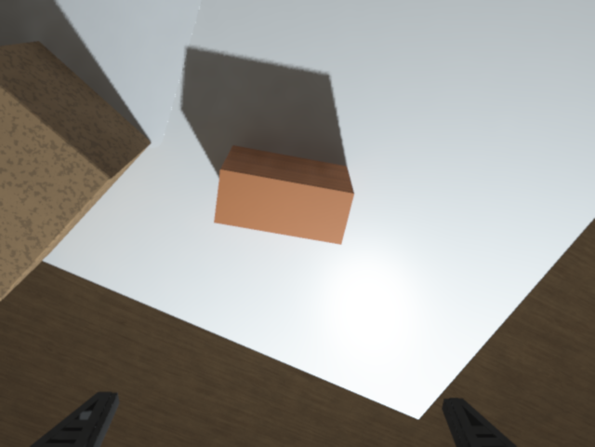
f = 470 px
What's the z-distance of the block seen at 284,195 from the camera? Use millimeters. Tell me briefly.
Around 295 millimeters.

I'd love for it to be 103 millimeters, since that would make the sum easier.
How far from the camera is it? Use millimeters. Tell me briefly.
Estimated at 295 millimeters.

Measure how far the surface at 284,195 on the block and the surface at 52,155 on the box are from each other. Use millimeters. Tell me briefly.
Around 134 millimeters, point to point.

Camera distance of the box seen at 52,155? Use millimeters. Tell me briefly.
I'd estimate 261 millimeters.

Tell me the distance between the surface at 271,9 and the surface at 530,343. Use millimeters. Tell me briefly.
Around 1527 millimeters.

